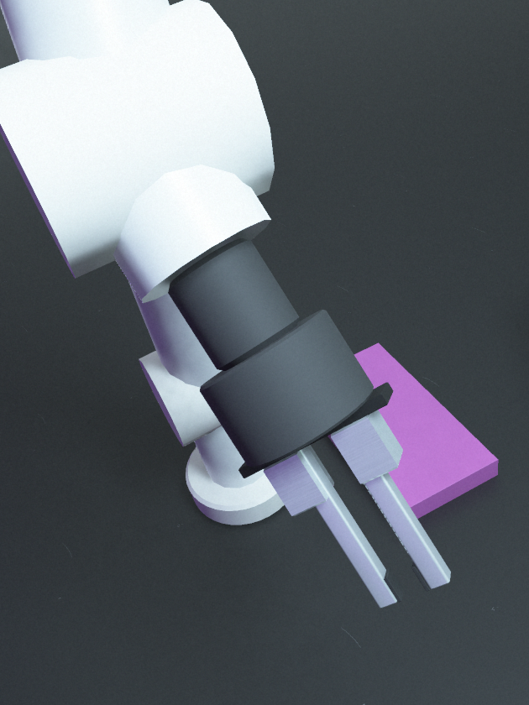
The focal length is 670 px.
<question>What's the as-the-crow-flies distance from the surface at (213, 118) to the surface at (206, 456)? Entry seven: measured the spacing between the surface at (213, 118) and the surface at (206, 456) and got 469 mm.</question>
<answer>469 mm</answer>
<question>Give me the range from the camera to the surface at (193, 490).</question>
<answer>approx. 738 mm</answer>
